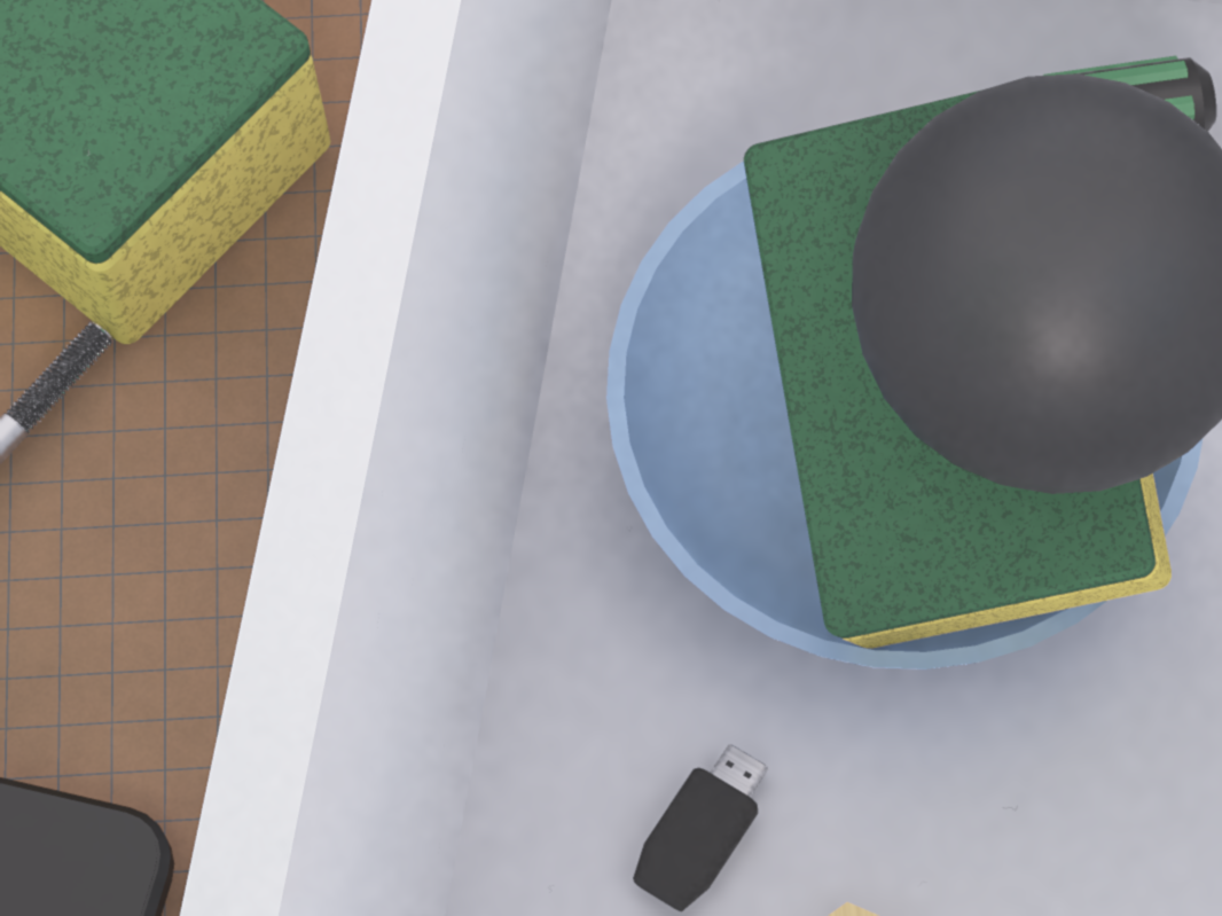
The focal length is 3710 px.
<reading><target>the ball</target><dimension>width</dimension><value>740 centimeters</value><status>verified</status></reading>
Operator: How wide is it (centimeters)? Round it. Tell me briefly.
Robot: Roughly 6 centimeters. The 740 centimeters figure must have the wrong number or unit.
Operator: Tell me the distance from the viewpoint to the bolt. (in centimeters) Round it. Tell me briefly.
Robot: I'd say 67 centimeters.
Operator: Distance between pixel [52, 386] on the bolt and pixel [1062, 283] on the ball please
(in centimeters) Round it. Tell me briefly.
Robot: They're about 21 centimeters apart.
